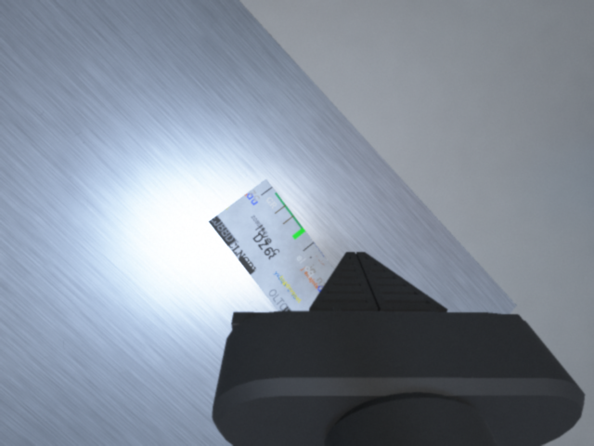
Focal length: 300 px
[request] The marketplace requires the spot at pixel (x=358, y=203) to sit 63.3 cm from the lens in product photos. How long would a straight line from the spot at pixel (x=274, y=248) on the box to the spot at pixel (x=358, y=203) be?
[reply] Close to 19.8 cm.
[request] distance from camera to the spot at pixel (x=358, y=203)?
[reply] About 55.2 cm from the camera.
